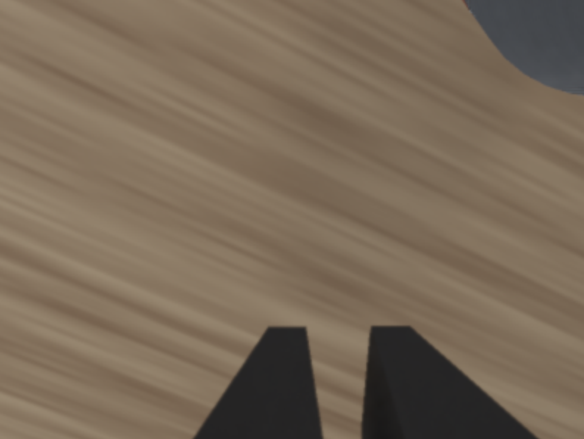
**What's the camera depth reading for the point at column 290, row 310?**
I'd say 28.7 centimetres.

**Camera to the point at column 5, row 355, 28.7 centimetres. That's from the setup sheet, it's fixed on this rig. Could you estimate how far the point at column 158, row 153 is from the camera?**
Depth: 25.4 centimetres.

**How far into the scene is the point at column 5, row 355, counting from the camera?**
You said it's 28.7 centimetres.

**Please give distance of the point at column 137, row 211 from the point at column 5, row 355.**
I get 6.7 centimetres.

